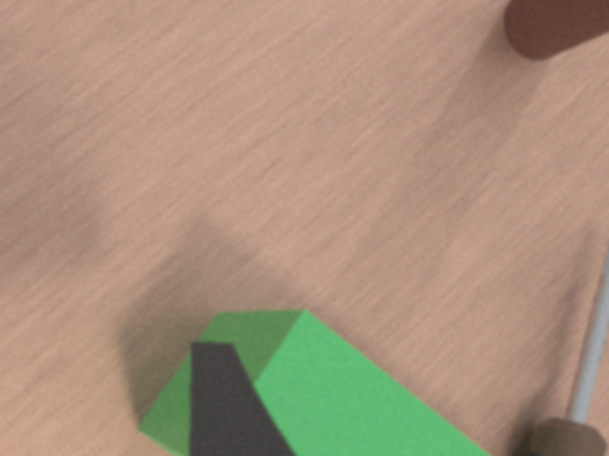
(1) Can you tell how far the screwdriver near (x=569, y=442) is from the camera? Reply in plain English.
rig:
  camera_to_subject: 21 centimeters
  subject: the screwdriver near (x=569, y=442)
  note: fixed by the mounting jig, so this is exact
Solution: The camera is 21 centimeters from the screwdriver near (x=569, y=442).
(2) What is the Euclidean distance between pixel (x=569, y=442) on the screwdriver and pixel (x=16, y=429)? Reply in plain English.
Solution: I get 13 centimeters.
